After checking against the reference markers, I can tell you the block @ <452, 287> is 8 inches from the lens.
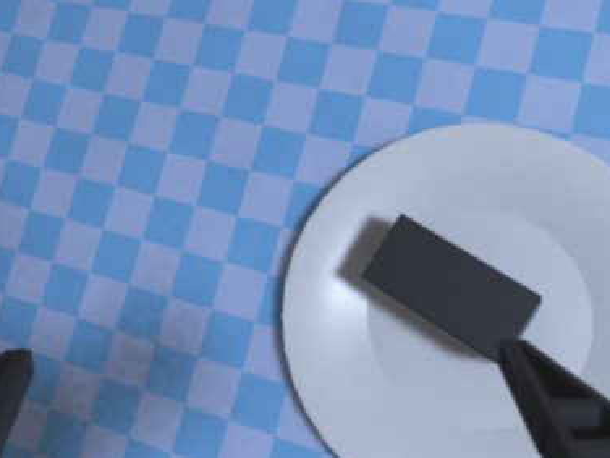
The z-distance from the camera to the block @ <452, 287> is 8 inches.
